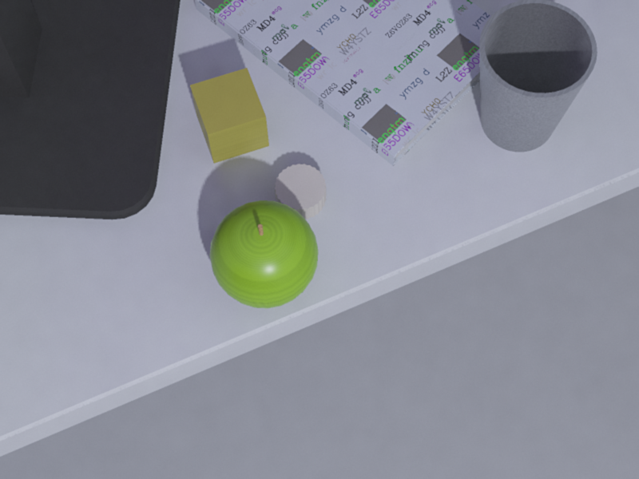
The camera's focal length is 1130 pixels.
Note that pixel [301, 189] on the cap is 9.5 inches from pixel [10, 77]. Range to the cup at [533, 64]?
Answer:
34.6 inches
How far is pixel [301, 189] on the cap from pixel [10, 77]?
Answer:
9.5 inches
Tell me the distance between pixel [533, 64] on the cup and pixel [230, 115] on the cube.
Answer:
9.4 inches
